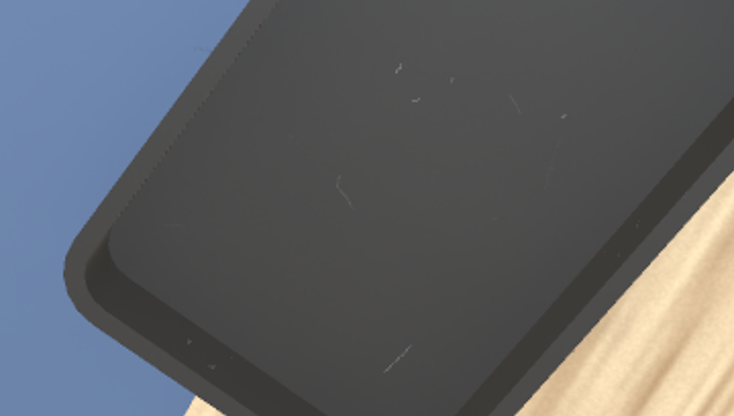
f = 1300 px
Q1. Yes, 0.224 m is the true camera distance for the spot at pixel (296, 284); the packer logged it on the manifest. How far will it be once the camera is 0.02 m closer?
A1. That comes to 0.204 m.

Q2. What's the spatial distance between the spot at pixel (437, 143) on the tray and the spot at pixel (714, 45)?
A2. Straight line: 0.047 m.

